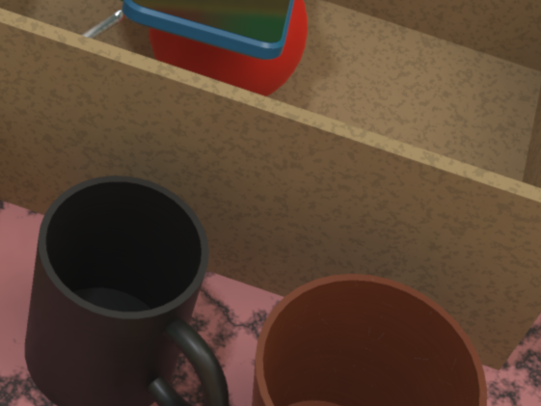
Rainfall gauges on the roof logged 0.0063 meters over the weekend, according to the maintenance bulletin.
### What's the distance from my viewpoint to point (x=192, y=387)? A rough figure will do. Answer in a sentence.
I'd say 0.61 meters.

